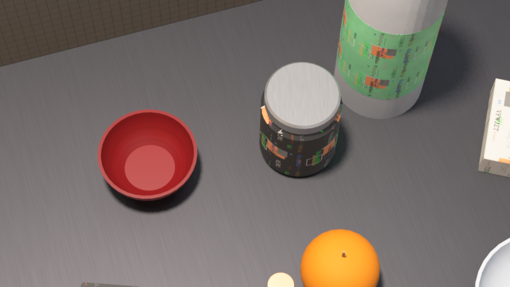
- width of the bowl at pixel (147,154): 9 centimeters
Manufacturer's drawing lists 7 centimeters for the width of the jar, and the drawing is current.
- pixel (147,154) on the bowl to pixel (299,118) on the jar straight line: 17 centimeters
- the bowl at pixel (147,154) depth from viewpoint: 105 centimeters
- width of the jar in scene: 7 centimeters
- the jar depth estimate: 97 centimeters
